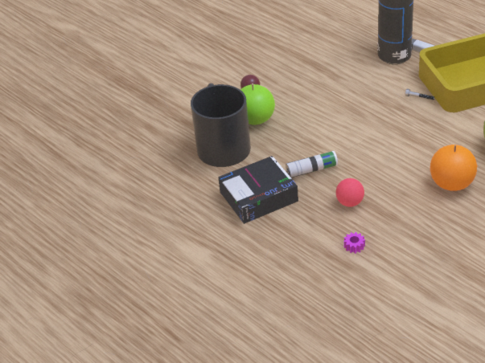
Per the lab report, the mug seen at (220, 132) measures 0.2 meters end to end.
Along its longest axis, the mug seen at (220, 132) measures 0.2 meters.
